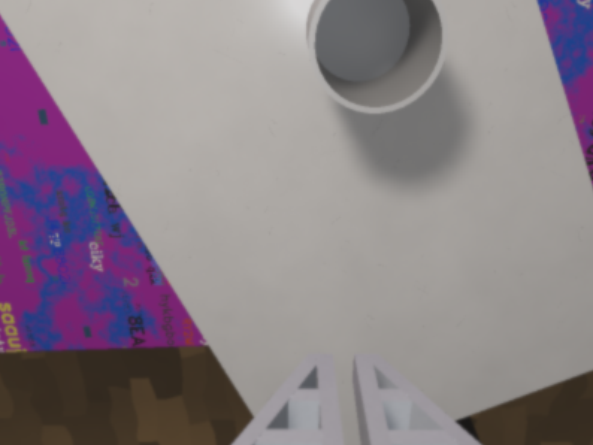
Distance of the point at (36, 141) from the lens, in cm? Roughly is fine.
Approximately 43 cm.
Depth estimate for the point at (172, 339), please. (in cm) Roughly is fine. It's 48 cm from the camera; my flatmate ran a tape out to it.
48 cm.
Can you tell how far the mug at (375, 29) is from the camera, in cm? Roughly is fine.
Approximately 40 cm.
